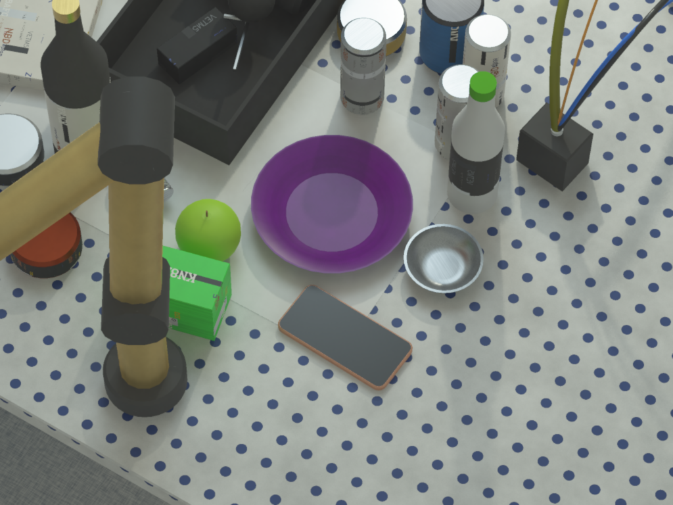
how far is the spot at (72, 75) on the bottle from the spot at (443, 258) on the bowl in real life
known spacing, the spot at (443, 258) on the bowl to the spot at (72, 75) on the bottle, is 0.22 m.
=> 0.22 m
